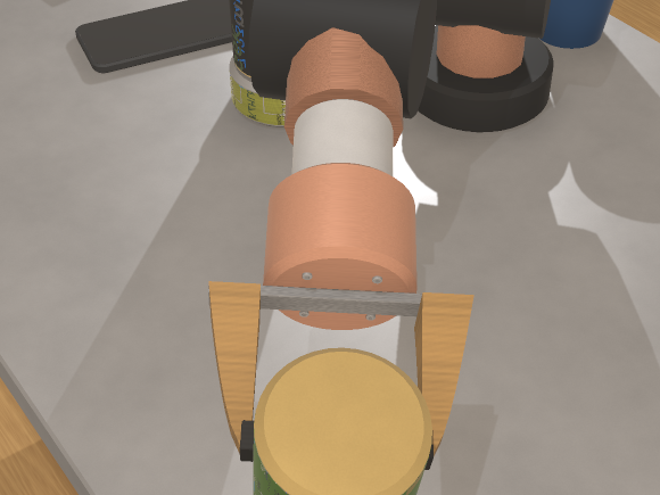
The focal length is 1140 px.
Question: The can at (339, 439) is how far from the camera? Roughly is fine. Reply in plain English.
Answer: The can at (339, 439) sits about 46 cm away.

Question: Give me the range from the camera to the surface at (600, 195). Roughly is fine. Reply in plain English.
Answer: The surface at (600, 195) sits about 79 cm away.

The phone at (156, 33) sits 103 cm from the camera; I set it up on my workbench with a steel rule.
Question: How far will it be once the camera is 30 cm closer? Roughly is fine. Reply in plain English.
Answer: That comes to 73 cm.

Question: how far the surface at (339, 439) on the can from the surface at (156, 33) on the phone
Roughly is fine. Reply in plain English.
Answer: I get 61 cm.

